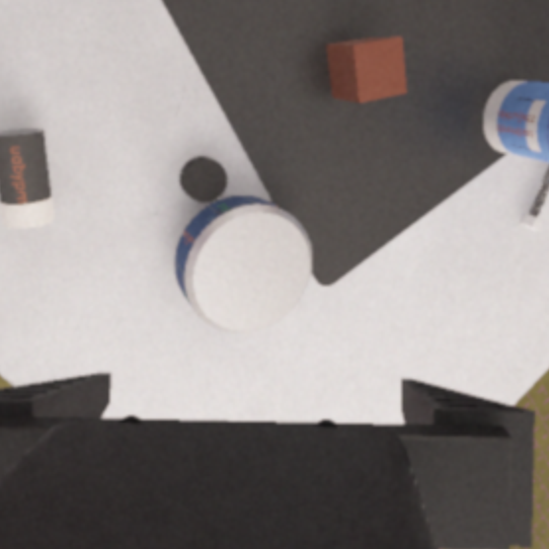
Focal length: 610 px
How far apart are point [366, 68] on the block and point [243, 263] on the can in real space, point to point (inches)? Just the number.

5.7

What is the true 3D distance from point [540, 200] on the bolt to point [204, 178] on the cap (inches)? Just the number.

11.6

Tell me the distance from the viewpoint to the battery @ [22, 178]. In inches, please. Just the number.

12.7

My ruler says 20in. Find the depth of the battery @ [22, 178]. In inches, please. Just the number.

20

